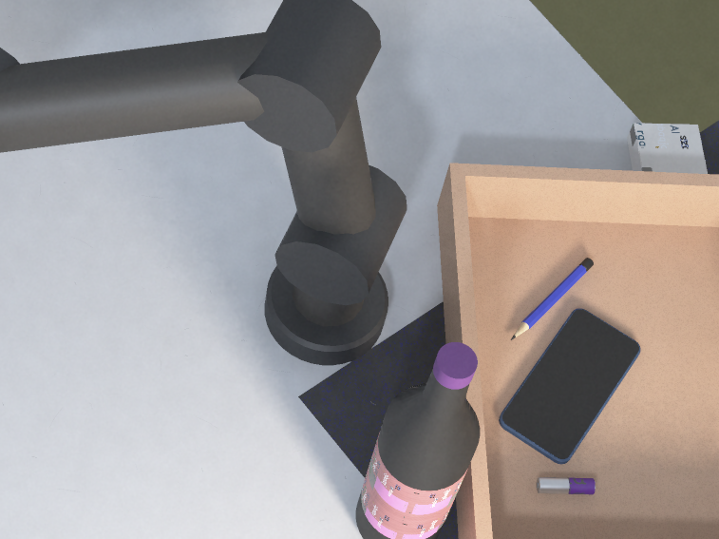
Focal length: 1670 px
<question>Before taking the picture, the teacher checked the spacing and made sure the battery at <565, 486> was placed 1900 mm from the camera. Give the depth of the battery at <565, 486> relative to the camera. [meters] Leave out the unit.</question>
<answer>1.9</answer>
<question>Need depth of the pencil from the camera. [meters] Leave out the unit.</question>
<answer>2.04</answer>
